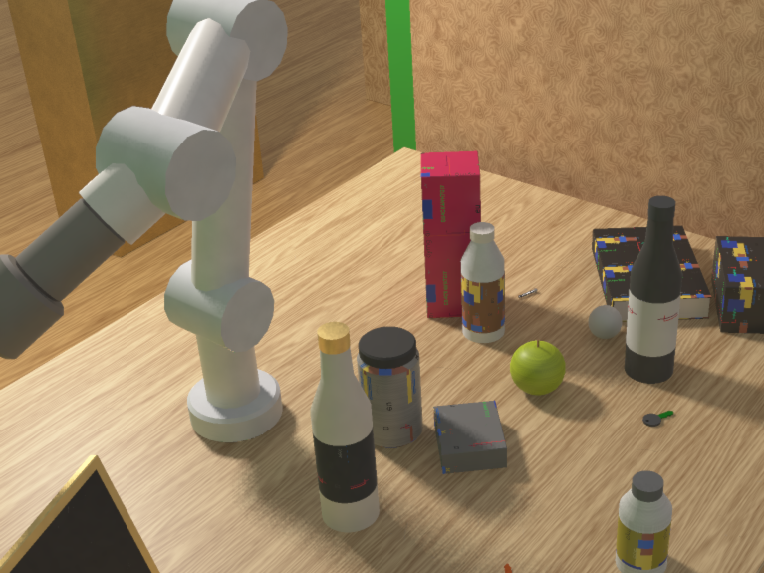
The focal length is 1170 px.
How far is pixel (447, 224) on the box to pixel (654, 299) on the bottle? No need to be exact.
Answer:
Taking depth into account, pixel (447, 224) on the box and pixel (654, 299) on the bottle are 0.3 m apart.
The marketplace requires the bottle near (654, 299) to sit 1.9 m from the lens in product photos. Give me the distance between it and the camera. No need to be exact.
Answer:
In camera coordinates, the bottle near (654, 299) has a depth of 1.3 m.
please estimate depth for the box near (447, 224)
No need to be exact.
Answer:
The box near (447, 224) sits 1.5 m from the camera.
